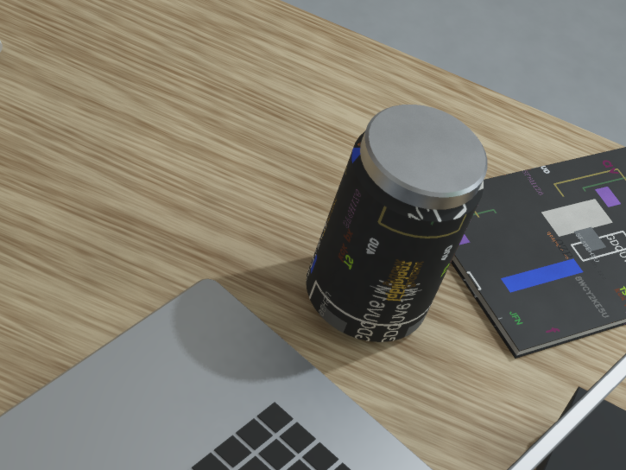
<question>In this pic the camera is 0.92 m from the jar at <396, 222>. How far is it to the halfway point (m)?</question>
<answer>0.46</answer>
